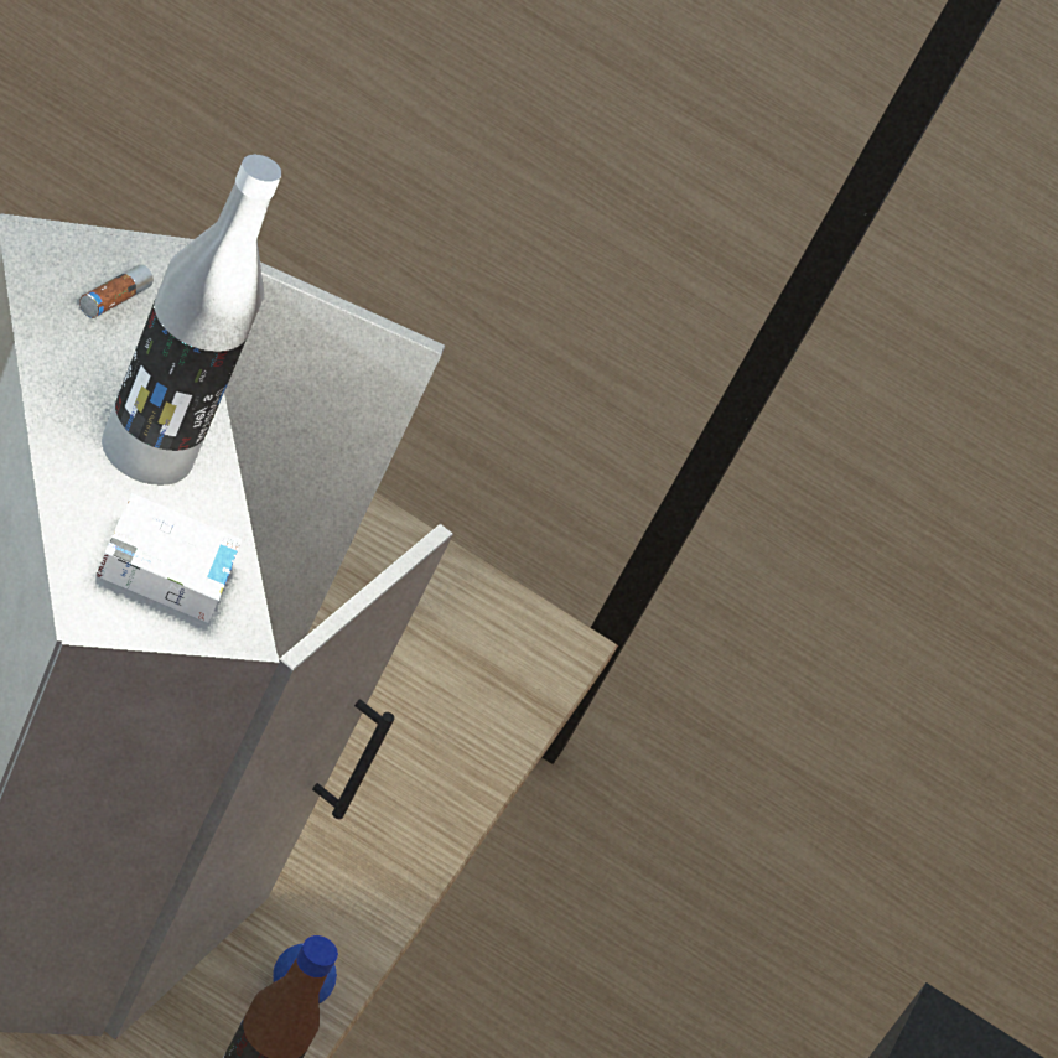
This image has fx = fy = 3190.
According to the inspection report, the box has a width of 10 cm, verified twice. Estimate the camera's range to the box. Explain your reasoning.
Actual span ≈ 10.0 cm, as given
Opposite edges: (112, 534), (224, 581)
Span in the image = √((224 - 112)² + (581 - 534)²) = 121 px
Distance = focal length × actual span / span in the image = 3190 × 10.0 / 121 = 263.6 cm
